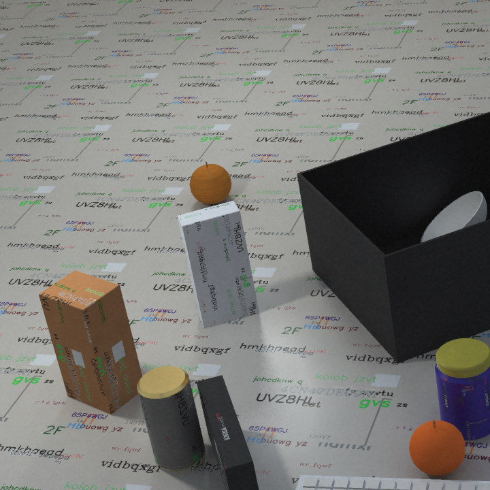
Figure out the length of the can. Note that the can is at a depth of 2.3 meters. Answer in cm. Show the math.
Depth = 230.0 cm (given)
Edge pixels: (159, 367), (184, 468)
Apparent size = √((184 - 159)² + (468 - 367)²) = 104 px
Focal length ≈ 1320 px
Physical size = depth · apparent size / focal length = 230.0 · 104 / 1320 = 18.1 cm
